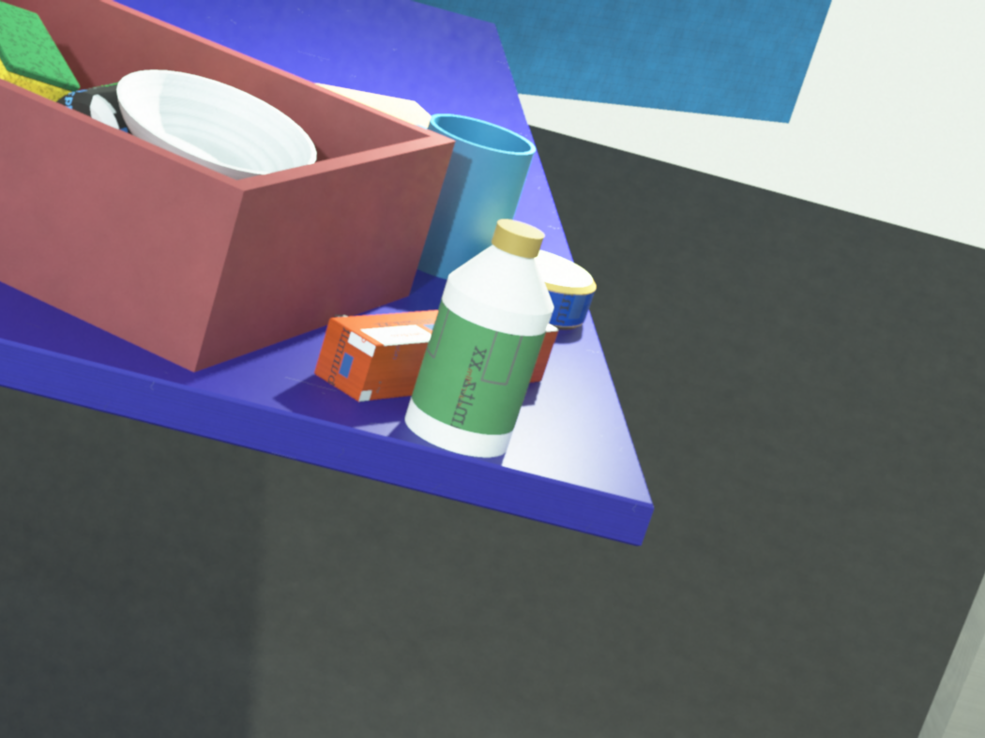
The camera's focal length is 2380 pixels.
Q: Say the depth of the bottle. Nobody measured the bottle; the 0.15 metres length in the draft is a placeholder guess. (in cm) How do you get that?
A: True size ≈ 14.6 cm
Edges: (450, 450), (523, 223)
Size in pixels = √((523 - 450)² + (450 - 223)²) = 238 px
Depth = focal length · true size / size in pixels = 2380 · 14.6 / 238 = 146.0 cm
